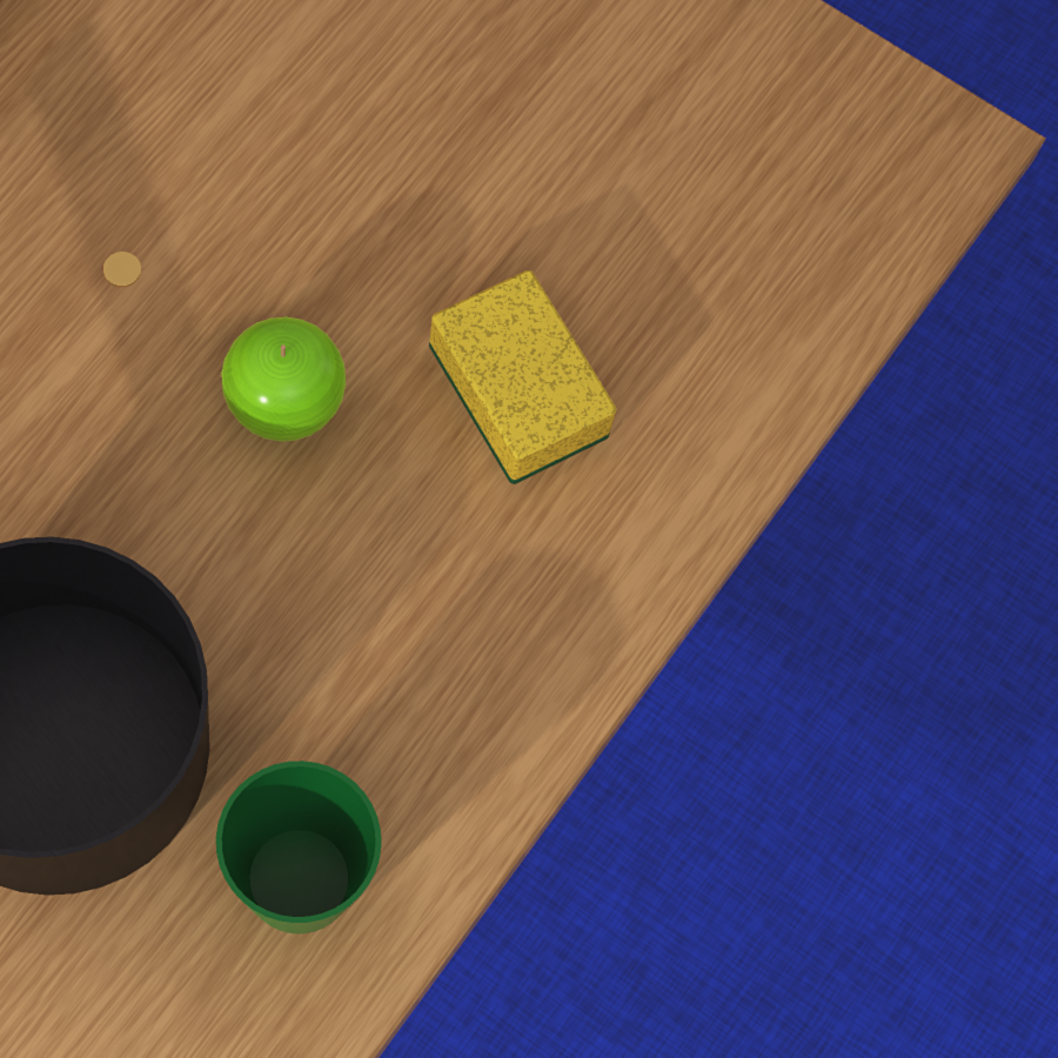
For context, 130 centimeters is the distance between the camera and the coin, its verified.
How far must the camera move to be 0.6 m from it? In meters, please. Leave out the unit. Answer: 0.7
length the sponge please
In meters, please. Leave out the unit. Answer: 0.09
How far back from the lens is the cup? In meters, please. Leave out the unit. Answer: 1.19
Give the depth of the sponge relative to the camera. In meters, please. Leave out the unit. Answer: 1.25
